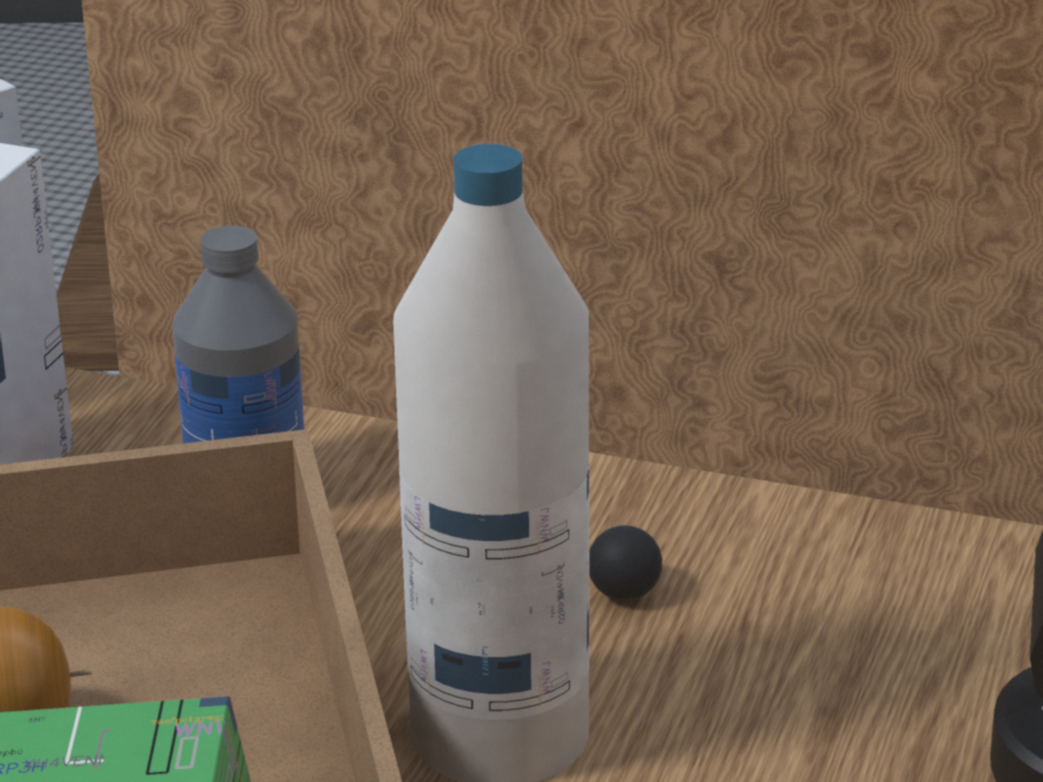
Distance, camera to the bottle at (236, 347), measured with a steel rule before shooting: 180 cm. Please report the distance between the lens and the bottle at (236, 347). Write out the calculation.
Distance from the camera ≈ 180.0 cm (from the question)
So the depth is 180.0 cm.
